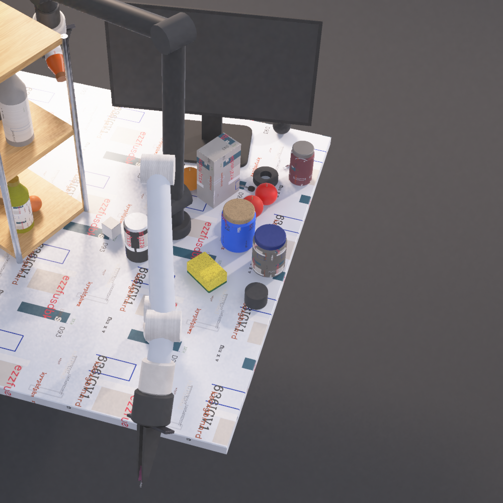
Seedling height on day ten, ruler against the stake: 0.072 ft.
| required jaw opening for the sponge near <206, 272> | 0.2 ft. |
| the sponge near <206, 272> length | 0.3 ft. |
